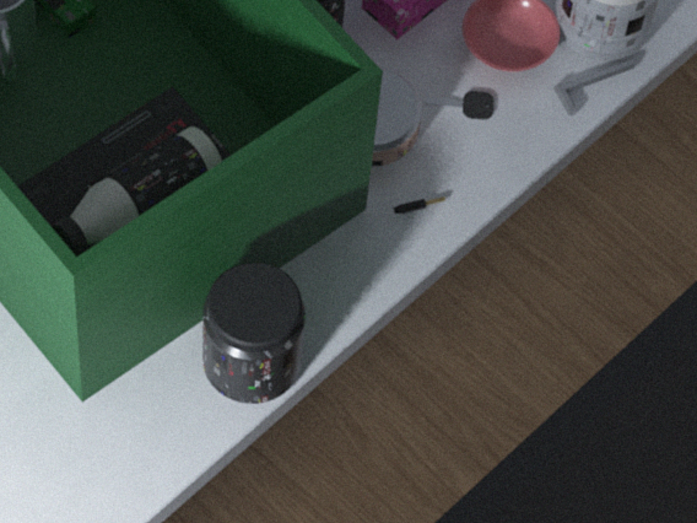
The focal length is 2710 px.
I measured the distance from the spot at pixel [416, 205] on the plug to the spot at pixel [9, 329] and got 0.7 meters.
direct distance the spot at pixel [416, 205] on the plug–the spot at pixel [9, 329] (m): 0.7
